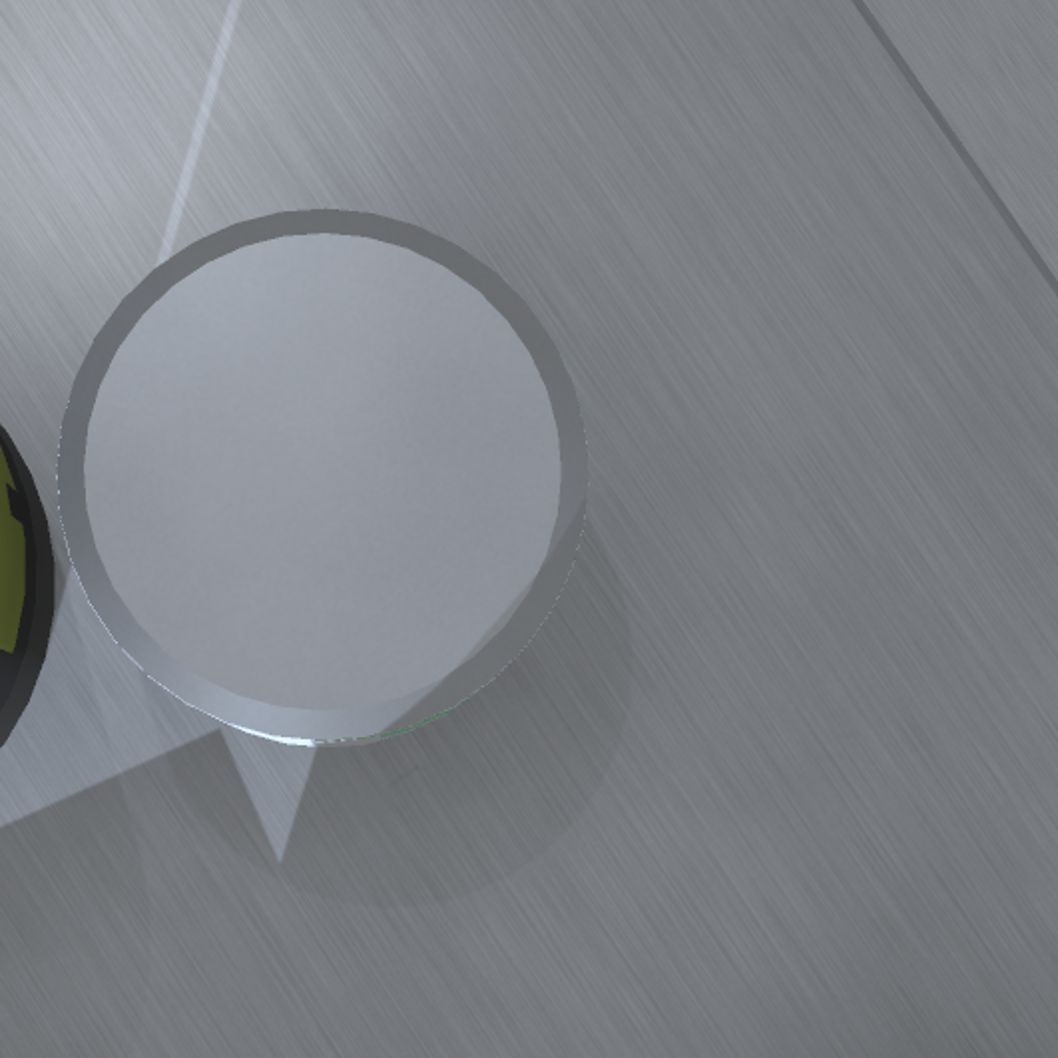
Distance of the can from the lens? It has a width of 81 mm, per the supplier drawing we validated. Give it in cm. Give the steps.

True span = 8.1 cm (from the question)
Opposite edges: (135, 661), (508, 288)
Span in pixels = sqrt((508 - 135)^2 + (661 - 288)^2) = 528 px
Focal length: about 4190 px
Distance = focal length * true span / span in pixels = 4190 * 8.1 / 528 = 64.3 cm
